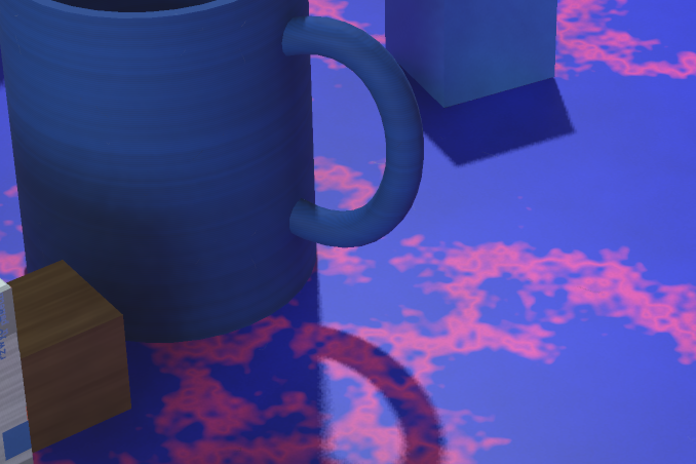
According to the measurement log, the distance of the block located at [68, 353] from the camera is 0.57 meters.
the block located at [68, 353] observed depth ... 0.57 meters
